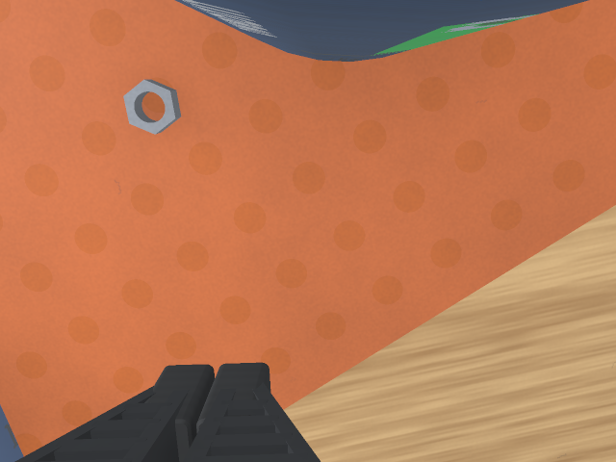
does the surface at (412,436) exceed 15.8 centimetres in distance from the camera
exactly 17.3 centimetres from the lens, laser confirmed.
yes
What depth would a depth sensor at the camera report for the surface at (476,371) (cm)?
16.6
